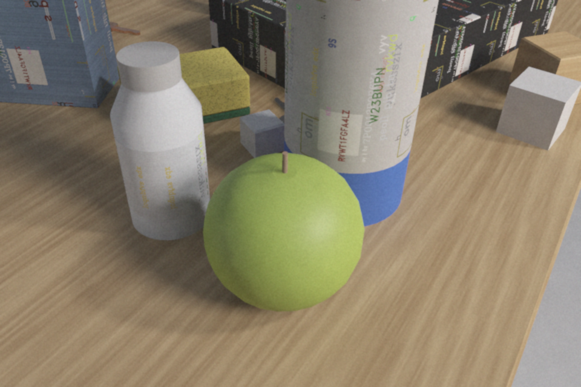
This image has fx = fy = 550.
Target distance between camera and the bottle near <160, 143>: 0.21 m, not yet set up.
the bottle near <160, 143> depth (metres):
0.27
